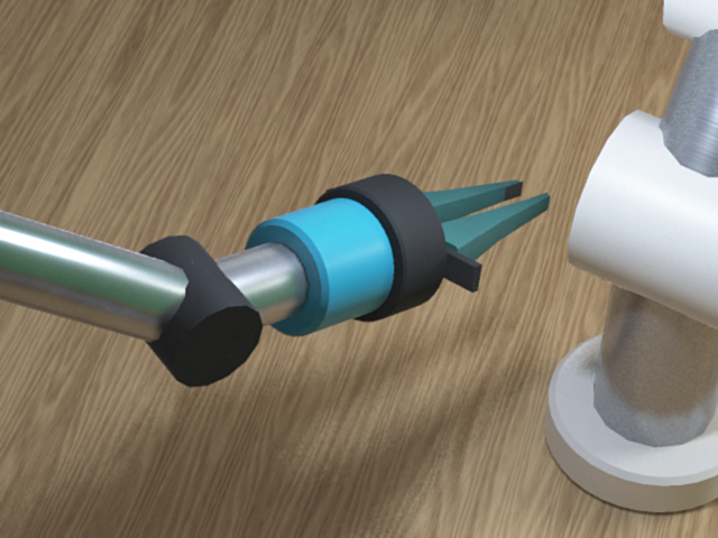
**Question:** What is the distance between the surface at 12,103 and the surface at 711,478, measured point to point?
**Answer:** roughly 0.61 m

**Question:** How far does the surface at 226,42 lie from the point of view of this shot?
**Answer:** It's 1.93 m away.

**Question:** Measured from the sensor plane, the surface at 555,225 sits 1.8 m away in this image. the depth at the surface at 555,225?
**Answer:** The answer is 1.8 m.

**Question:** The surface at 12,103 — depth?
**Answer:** 1.86 m.

